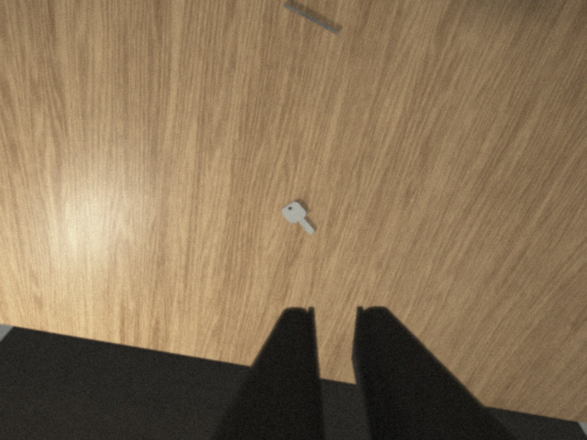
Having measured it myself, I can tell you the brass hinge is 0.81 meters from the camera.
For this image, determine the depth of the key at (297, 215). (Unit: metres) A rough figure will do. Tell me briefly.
Around 0.4 meters.
